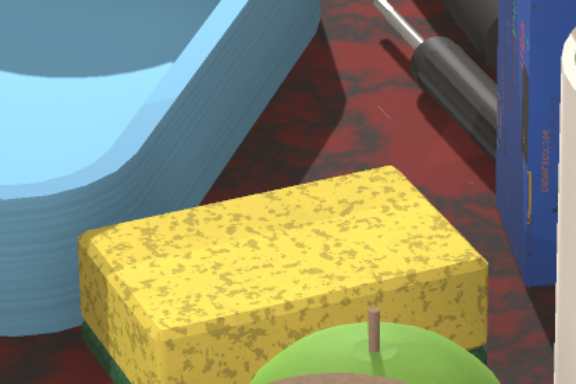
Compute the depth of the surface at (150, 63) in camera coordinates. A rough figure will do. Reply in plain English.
Approximately 103 centimetres.
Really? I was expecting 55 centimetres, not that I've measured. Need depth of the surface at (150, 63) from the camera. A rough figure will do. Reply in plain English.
Its depth is about 103 centimetres.
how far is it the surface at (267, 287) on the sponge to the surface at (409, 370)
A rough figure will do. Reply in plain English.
10 centimetres
